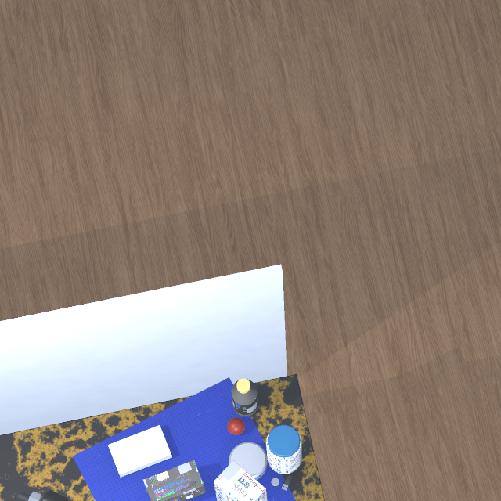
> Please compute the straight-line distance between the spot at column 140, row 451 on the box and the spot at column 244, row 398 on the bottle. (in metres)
0.27
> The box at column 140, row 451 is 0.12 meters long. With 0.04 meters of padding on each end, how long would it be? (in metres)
0.2
